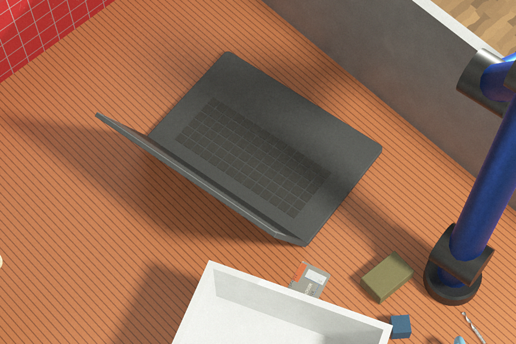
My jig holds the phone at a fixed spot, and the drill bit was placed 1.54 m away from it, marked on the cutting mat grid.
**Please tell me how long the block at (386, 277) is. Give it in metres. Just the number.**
0.08

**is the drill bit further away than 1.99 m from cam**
Nope

